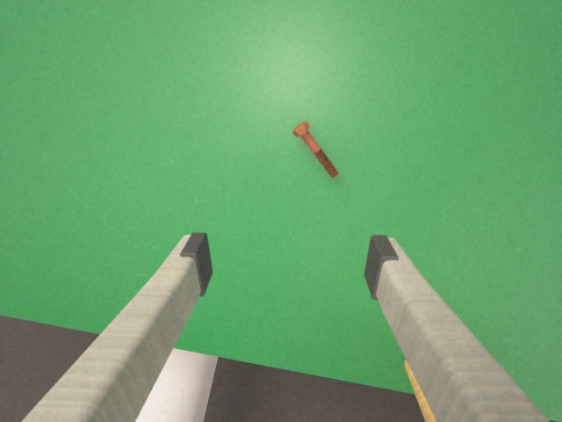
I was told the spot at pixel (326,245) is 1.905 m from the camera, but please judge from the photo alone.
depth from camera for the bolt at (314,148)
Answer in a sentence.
The camera sees the bolt at (314,148) at a depth of 0.143 m.
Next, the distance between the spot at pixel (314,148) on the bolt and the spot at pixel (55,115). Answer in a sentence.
Measured in 3D, the distance from the spot at pixel (314,148) on the bolt to the spot at pixel (55,115) is 0.136 m.
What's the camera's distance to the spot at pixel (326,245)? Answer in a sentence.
Along the camera's viewing axis, the spot at pixel (326,245) is 0.181 m out.
